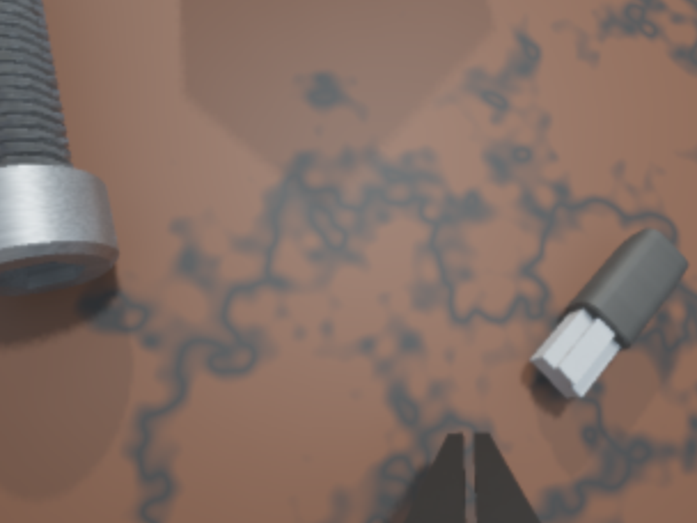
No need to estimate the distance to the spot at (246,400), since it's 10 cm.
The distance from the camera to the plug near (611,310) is 9.9 cm.
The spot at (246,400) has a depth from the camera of 10 cm.
